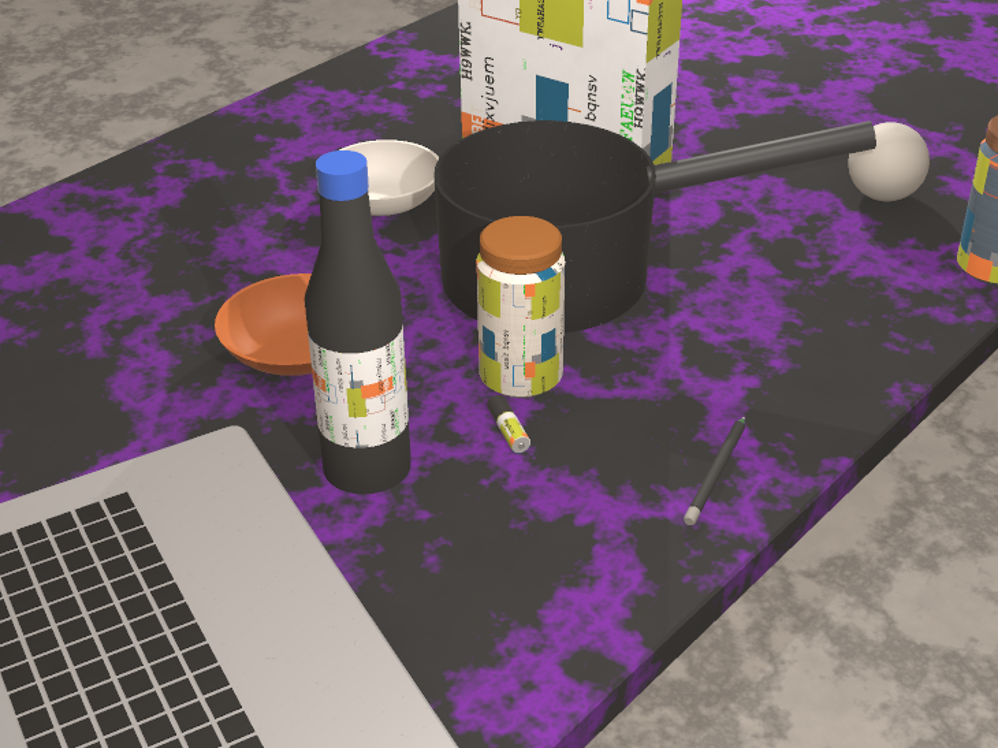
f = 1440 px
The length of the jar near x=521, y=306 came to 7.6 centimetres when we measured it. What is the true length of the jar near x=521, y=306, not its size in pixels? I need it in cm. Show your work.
Physical size ≈ 7.6 cm (your figure)
So the length is 7.6 cm.
